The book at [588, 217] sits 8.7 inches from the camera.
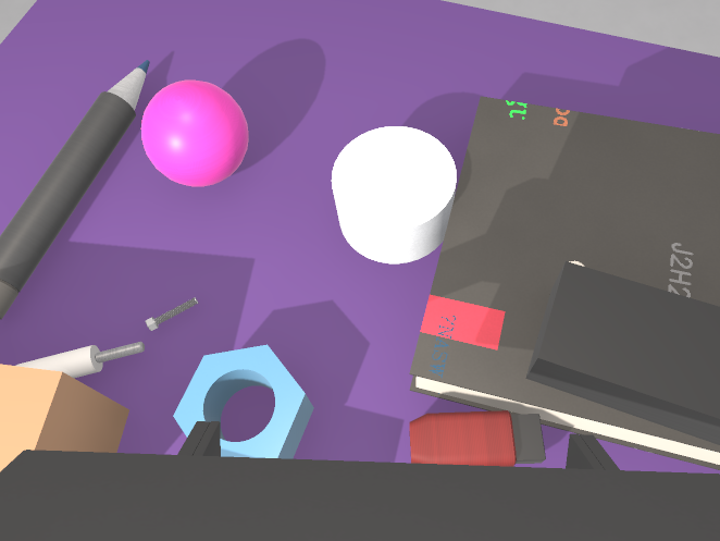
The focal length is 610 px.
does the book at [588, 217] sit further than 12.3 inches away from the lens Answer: No.
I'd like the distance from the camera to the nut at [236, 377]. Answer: 8.4 inches.
